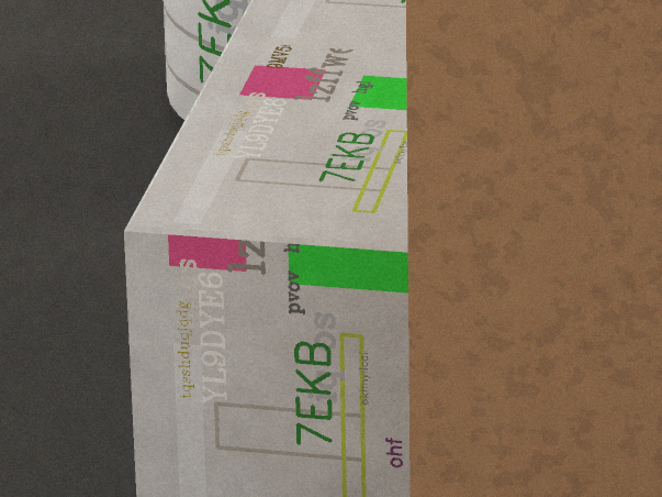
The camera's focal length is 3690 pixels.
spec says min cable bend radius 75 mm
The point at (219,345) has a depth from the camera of 615 mm.
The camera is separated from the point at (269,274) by 607 mm.
